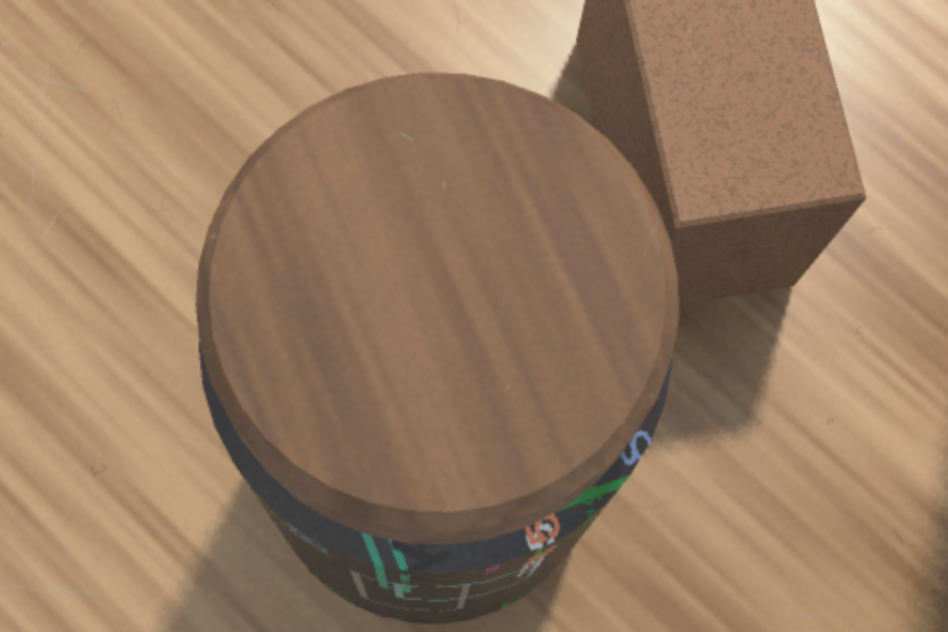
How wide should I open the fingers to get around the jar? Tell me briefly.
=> 65mm or so.
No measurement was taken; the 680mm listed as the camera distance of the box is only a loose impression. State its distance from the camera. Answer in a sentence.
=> It's roughly 229mm from the lens.
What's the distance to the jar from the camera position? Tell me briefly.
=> Maybe 158mm.
